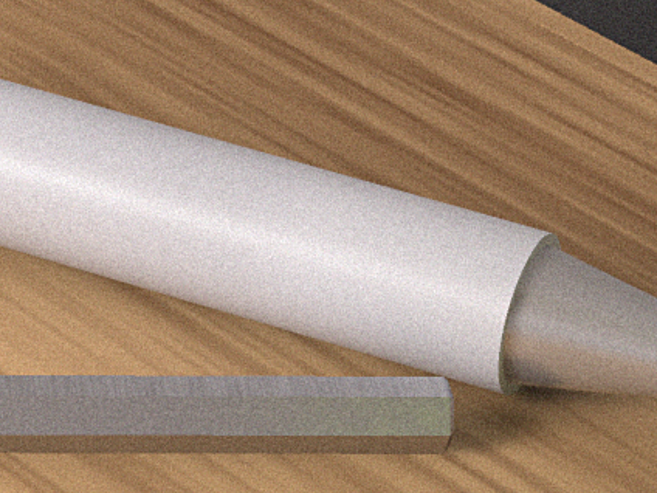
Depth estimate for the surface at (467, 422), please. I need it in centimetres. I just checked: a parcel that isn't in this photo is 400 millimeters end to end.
Approximately 44.7 centimeters.

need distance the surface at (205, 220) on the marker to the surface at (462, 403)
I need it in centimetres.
Approximately 3.1 centimeters.

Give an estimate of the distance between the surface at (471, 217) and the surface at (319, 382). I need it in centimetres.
Approximately 2.4 centimeters.

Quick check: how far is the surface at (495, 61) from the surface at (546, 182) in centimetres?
Approximately 2.9 centimeters.

